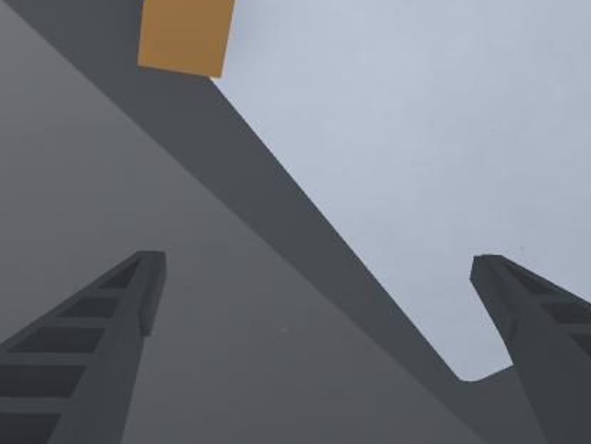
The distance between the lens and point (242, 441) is 0.389 m.
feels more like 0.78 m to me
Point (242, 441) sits 0.389 m from the camera.
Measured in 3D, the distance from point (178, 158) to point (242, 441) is 0.226 m.
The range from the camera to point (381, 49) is 0.225 m.
